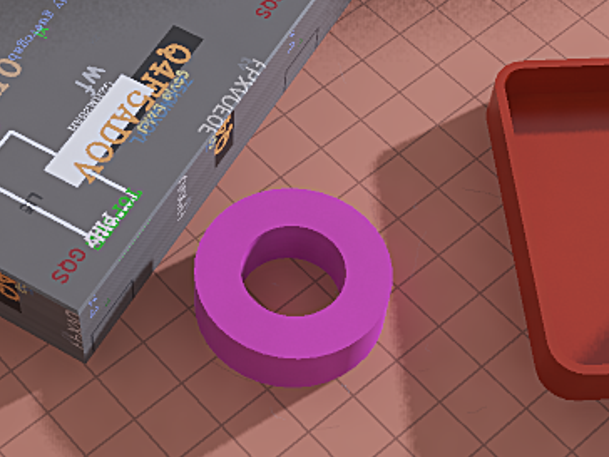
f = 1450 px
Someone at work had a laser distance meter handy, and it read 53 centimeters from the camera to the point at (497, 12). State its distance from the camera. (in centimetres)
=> 53 centimeters.
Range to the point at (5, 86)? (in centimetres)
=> 46 centimeters.
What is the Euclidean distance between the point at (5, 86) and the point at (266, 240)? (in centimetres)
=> 10 centimeters.
